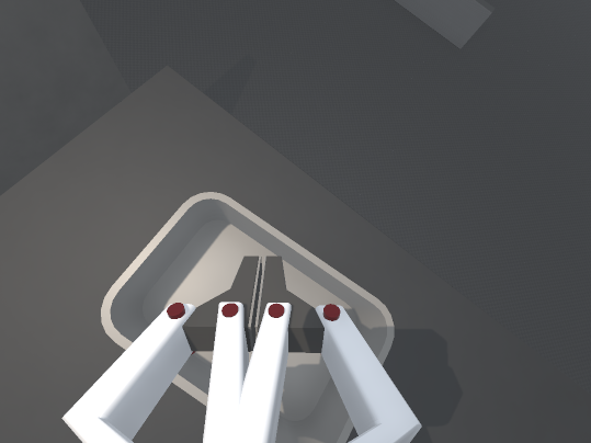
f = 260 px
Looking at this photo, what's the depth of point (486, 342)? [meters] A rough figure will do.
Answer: about 0.34 meters
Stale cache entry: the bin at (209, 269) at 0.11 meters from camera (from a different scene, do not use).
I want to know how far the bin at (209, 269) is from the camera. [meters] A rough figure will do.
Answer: about 0.3 meters
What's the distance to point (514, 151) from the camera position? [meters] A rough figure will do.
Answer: about 1.68 meters
